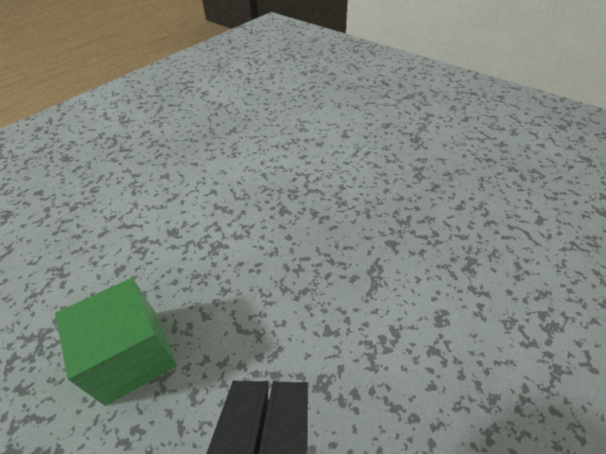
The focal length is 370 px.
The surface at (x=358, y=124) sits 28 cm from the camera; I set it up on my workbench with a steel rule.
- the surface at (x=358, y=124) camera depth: 28 cm
